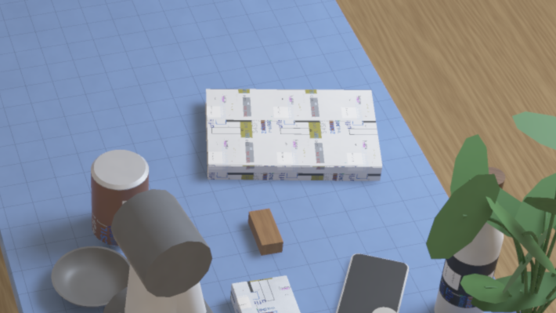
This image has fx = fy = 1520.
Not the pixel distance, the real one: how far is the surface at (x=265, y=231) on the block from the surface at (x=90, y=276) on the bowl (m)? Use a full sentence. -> The vector from the surface at (x=265, y=231) on the block to the surface at (x=90, y=276) on the bowl has a length of 0.24 metres.
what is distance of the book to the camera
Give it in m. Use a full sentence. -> The camera sees the book at a depth of 2.08 metres.
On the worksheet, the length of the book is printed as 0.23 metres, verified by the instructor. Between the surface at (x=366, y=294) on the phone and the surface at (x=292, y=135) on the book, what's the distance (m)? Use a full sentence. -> As the crow flies, the surface at (x=366, y=294) on the phone to the surface at (x=292, y=135) on the book is 0.28 metres.
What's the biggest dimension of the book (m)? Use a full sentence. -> The overall length of the book works out to 0.23 metres.
